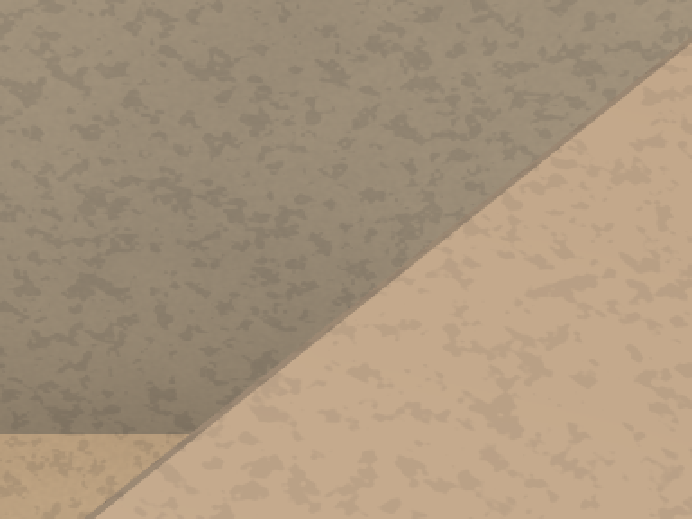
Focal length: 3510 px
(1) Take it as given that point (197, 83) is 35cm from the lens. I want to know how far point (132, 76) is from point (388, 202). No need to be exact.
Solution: It comes to 3cm.
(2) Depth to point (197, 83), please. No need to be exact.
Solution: The depth is 35cm.
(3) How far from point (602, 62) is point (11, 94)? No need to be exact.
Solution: 6cm
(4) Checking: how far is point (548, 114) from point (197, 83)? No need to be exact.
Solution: Straight line: 4cm.
